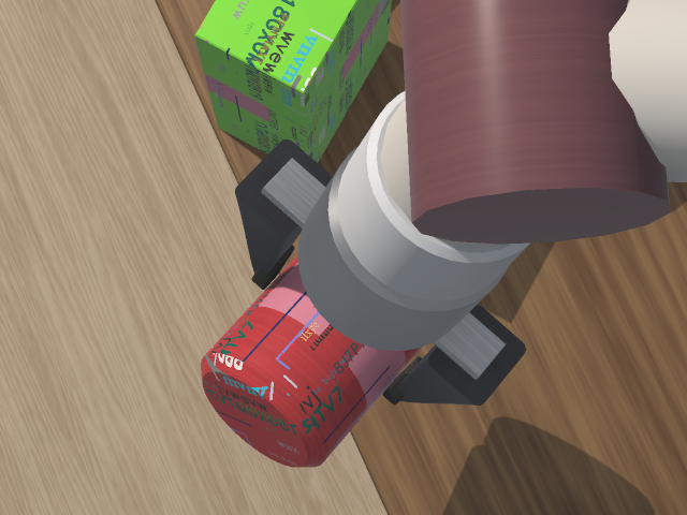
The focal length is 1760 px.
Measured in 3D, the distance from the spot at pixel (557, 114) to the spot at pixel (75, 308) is 1347 mm.
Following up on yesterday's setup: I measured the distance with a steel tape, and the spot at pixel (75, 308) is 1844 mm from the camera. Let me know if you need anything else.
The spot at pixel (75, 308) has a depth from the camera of 1844 mm.
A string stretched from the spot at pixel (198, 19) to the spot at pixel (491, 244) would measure 450 mm.
